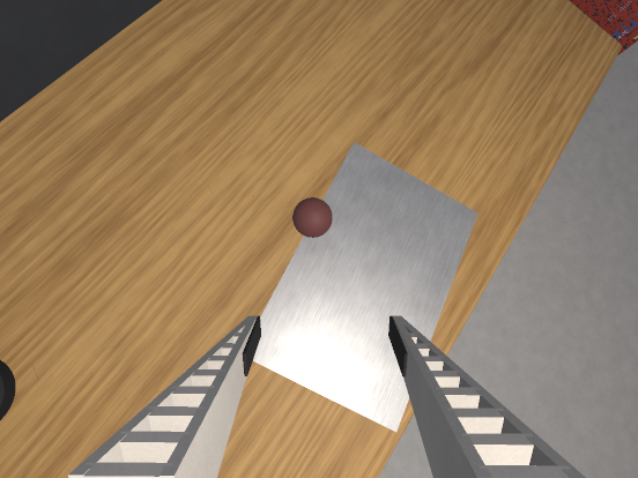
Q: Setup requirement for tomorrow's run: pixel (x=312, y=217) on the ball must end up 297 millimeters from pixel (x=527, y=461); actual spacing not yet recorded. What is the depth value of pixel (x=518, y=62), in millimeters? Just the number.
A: 653
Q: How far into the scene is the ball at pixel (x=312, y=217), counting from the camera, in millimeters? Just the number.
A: 433
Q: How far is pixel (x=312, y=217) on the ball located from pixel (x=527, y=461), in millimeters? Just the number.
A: 372
